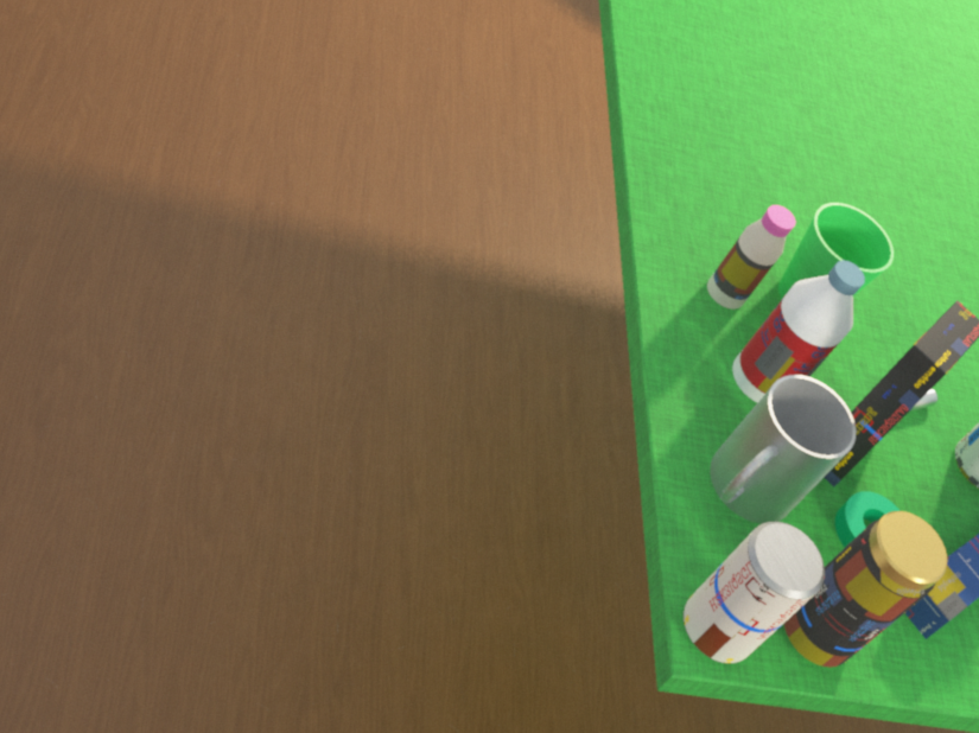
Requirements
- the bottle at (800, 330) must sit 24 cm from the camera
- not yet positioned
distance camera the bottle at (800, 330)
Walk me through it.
Physical size ≈ 6.4 cm
Endpoints: (775, 308), (828, 354)
Apparent size = sqrt((828 - 775)^2 + (354 - 308)^2) = 70 px
Focal length ≈ 1350 px
Depth = focal length * physical size / apparent size = 1350 * 6.4 / 70 = 123.4 cm
